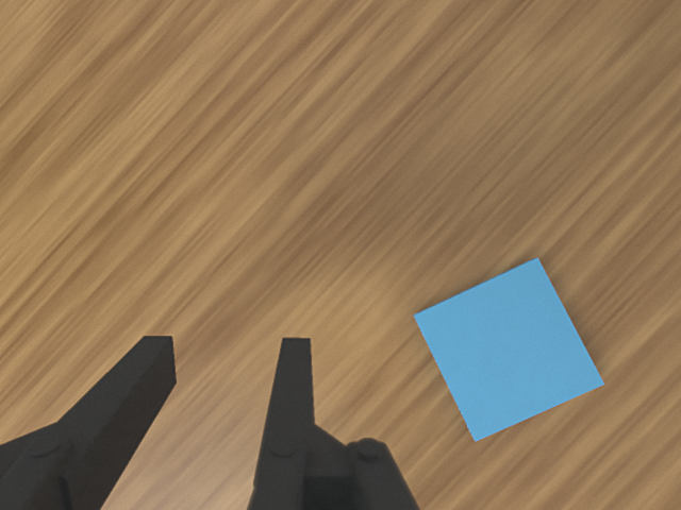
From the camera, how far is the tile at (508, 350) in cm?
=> 16 cm.
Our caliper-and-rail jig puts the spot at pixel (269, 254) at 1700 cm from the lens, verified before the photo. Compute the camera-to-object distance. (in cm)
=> About 17 cm, going by the photo. Is 1700 cm a typo?
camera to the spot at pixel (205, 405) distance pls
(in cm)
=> 17 cm.
